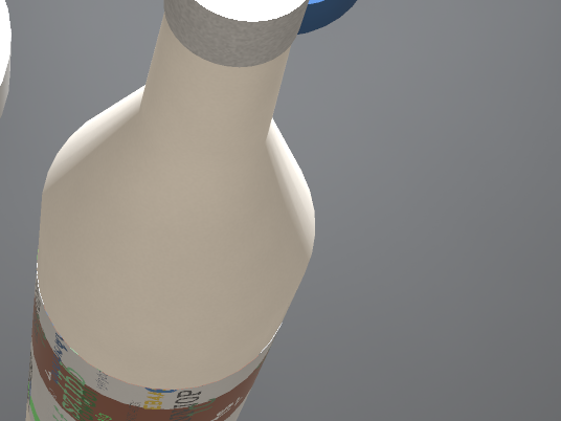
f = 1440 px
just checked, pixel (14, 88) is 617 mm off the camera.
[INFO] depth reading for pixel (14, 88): 617 mm.
